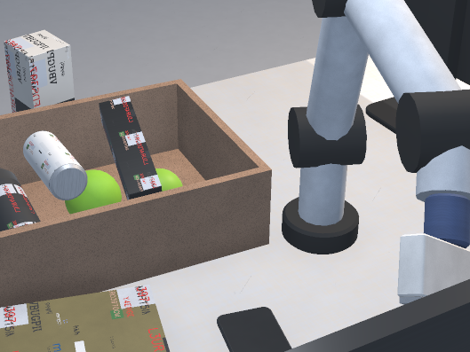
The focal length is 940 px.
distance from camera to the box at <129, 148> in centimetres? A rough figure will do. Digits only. 129
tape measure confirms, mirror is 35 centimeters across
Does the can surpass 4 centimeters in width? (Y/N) Y
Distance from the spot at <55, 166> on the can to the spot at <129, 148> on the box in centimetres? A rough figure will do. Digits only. 11
